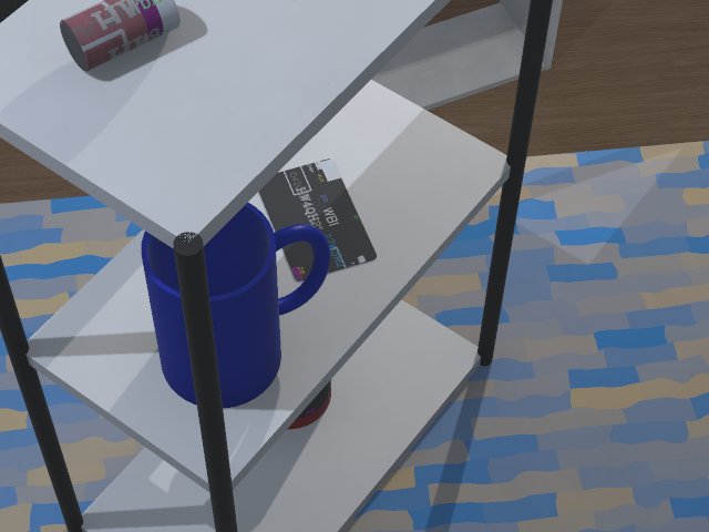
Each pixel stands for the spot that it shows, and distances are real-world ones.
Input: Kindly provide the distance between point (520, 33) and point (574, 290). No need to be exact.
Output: 140 cm
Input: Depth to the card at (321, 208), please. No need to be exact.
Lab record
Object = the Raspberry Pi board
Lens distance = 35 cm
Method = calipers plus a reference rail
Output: 94 cm
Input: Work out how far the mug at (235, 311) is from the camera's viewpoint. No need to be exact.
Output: 78 cm
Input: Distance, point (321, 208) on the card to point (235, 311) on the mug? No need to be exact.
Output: 18 cm
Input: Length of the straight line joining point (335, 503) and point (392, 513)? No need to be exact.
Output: 4 cm
